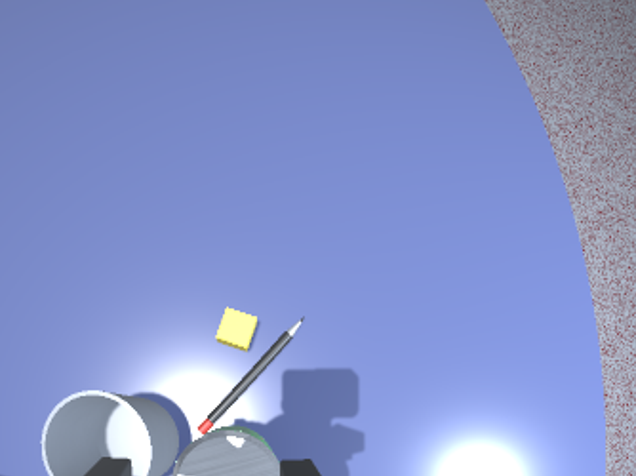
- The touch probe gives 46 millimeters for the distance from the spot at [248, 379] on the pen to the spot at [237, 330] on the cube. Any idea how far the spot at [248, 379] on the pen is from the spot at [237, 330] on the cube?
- I'll go with the given 46 millimeters.
